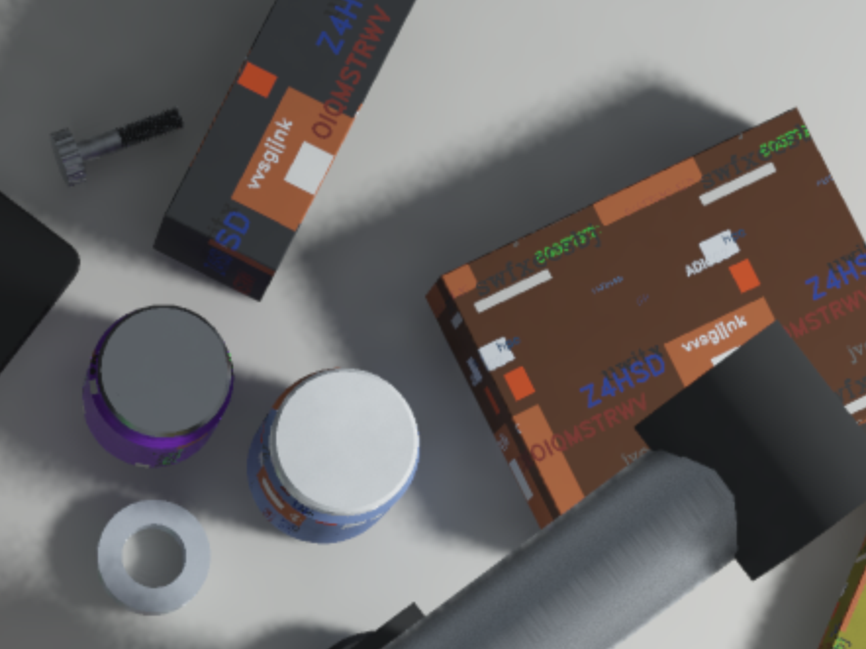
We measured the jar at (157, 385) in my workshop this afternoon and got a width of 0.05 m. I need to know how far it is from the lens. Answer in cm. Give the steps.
Physical size = 5.0 cm, as given
Endpoints: (90, 359), (223, 412)
Size in the image = √((223 - 90)² + (412 - 359)²) = 143 px
Focal length ≈ 4260 px
Distance from the camera = focal length × physical size / size in the image = 4260 × 5.0 / 143 = 149.0 cm
